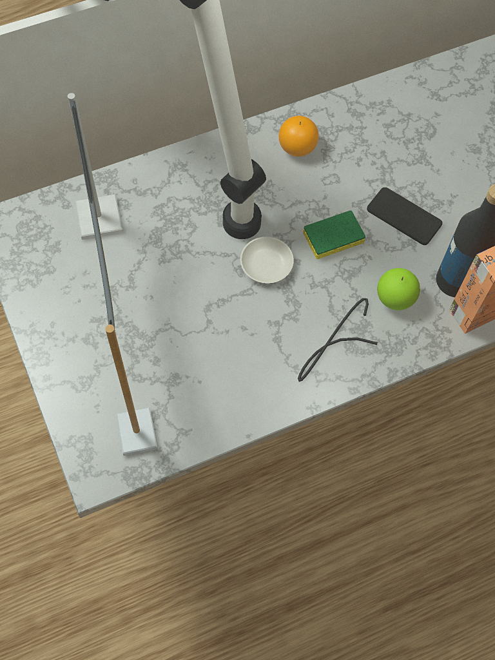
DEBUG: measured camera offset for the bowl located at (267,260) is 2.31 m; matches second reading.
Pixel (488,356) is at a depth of 3.46 m.
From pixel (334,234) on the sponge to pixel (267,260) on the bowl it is 0.18 m.
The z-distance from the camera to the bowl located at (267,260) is 2.31 m.
